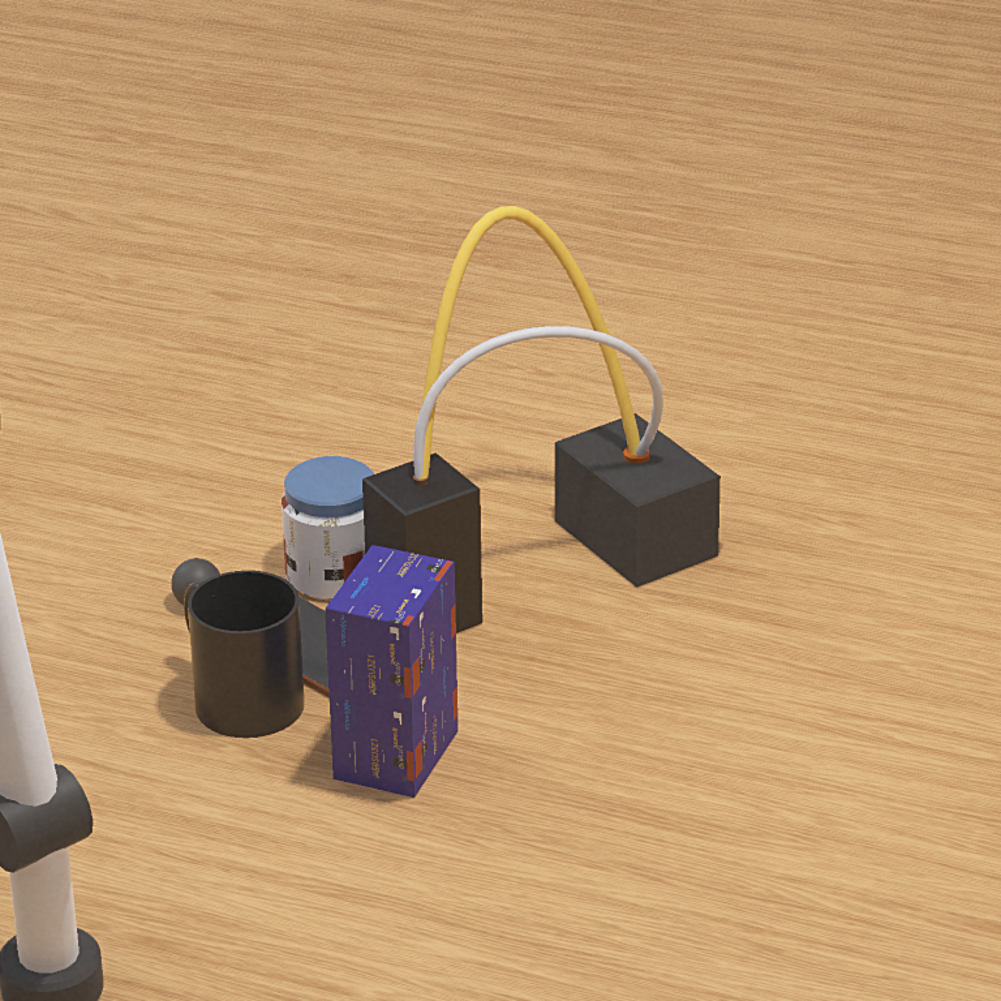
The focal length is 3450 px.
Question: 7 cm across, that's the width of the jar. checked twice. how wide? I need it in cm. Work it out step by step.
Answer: Real size = 7.0 cm, as given
There's nothing to calculate: the width is 7.0 cm.
